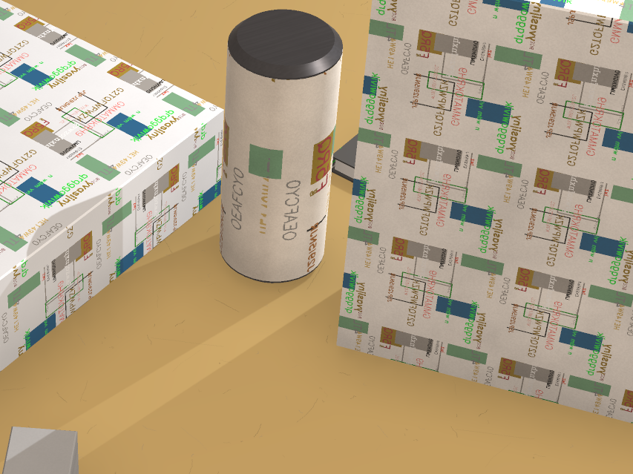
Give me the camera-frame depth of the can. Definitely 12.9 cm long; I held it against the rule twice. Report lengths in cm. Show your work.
Actual size ~ 12.9 cm (from the question)
Opposite edges: (275, 283), (286, 9)
Size in pixels = sqrt((286 - 275)**2 + (283 - 9)**2) = 274 px
Focal length ~ 1740 px
Distance = focal length * actual size / size in pixels = 1740 * 12.9 / 274 = 81.9 cm
